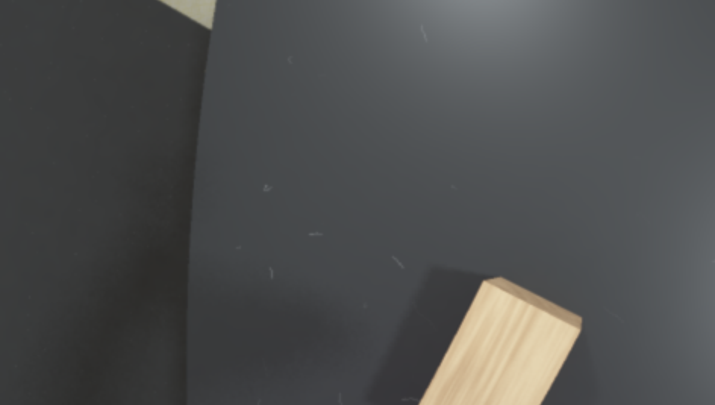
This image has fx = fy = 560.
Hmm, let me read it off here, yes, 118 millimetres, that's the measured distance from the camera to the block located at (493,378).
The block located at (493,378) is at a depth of 118 millimetres.
